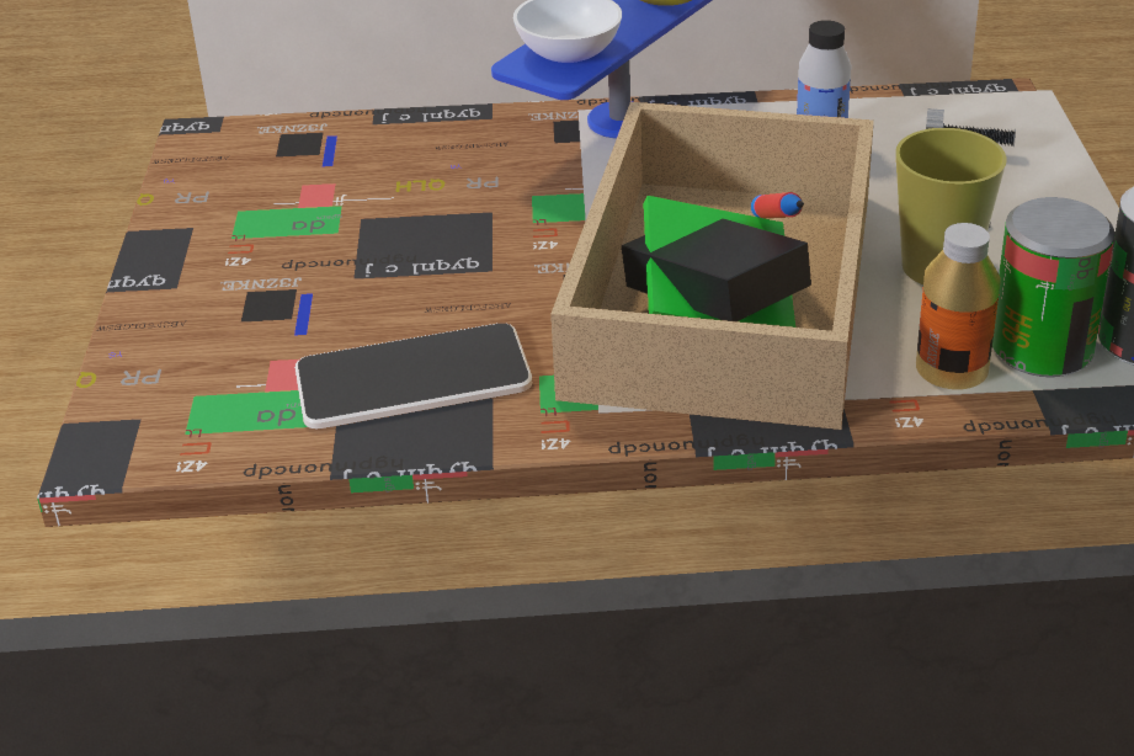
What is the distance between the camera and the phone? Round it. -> About 46 inches
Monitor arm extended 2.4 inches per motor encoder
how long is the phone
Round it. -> About 6 inches
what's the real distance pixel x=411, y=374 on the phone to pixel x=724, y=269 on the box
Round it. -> About 9 inches
